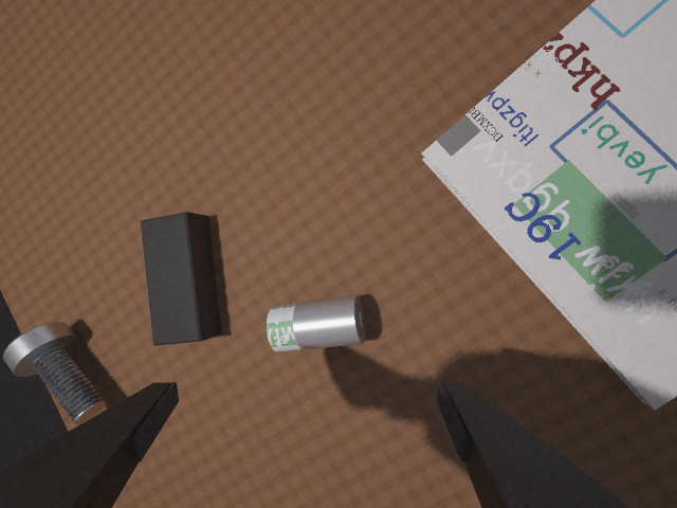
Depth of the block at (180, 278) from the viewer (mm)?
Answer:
That's 220 mm.
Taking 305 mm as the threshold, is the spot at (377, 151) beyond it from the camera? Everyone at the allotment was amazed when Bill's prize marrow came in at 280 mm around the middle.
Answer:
No.
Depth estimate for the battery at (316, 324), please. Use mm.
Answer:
The battery at (316, 324) sits about 197 mm away.
